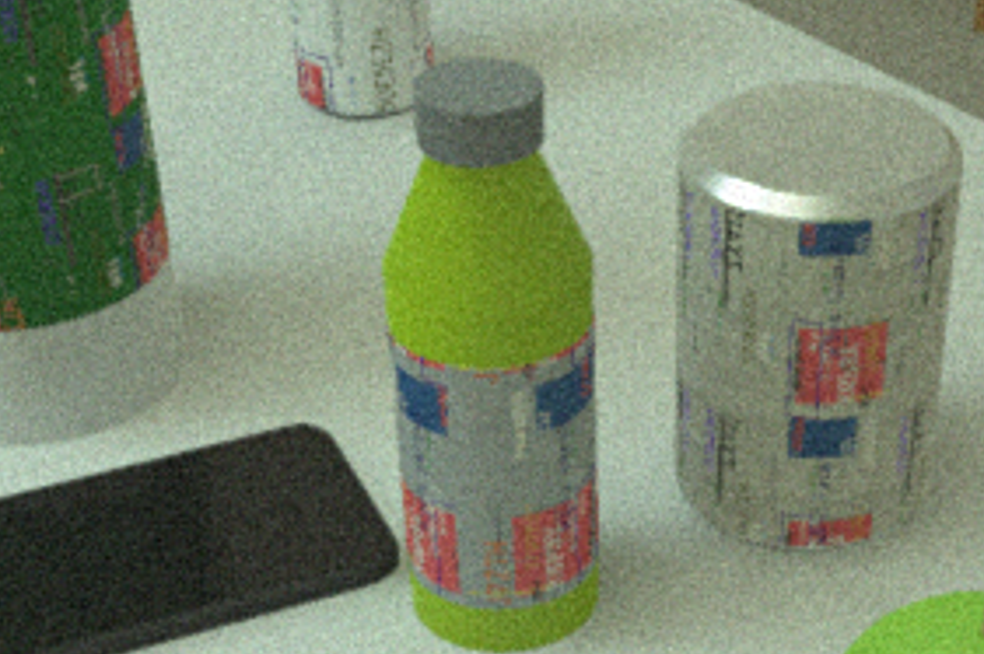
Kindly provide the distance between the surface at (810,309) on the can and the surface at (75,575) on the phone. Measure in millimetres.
210
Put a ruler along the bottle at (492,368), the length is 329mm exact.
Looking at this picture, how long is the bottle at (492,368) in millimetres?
329
